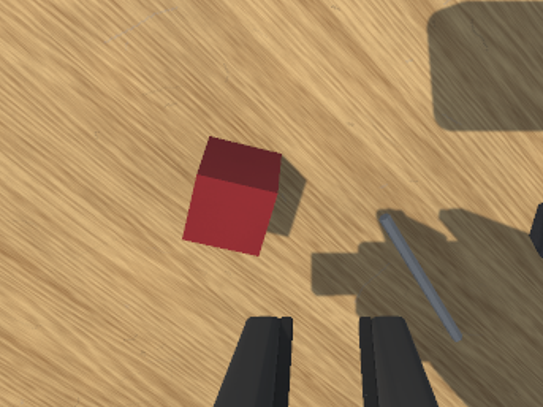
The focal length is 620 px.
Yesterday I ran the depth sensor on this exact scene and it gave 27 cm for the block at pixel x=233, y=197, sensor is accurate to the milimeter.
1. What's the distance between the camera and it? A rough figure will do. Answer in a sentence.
I'll go with the given 27 cm.
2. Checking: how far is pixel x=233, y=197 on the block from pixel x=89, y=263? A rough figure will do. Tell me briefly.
Straight line: 11 cm.
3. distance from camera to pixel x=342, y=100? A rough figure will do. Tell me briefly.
28 cm from the camera.
